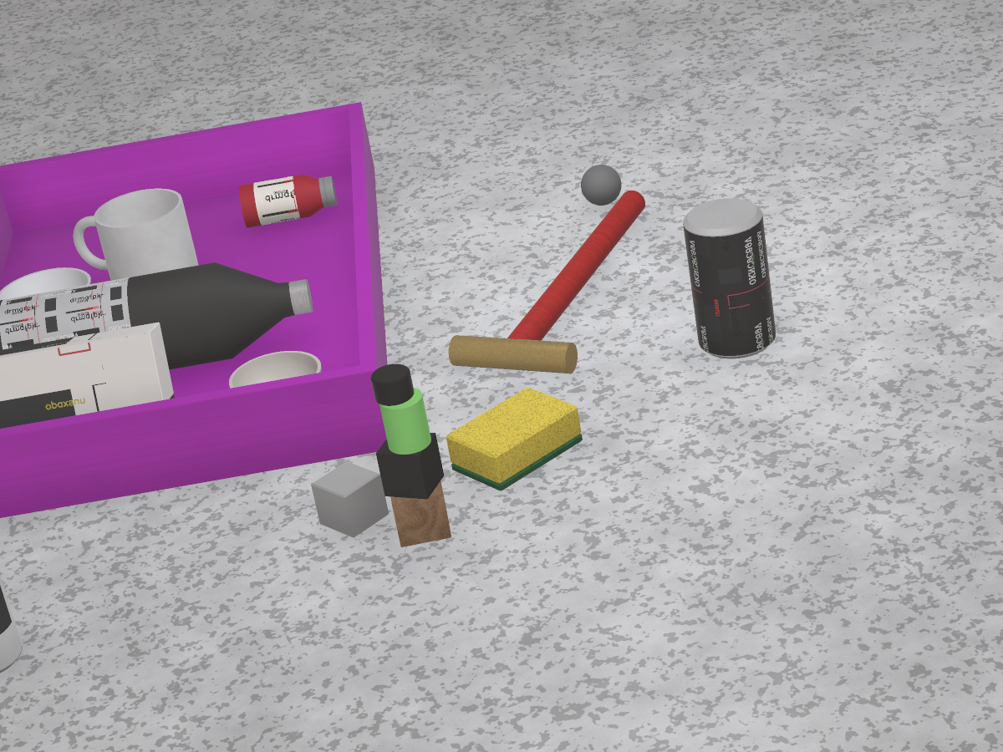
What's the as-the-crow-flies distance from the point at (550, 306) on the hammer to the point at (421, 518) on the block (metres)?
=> Around 0.34 metres.
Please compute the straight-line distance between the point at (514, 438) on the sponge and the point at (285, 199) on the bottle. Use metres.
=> Around 0.58 metres.
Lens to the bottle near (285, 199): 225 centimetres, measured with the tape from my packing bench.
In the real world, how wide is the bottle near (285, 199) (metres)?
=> 0.04 metres wide.
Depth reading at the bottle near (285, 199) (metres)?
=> 2.25 metres.
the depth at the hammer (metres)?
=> Depth: 1.98 metres.
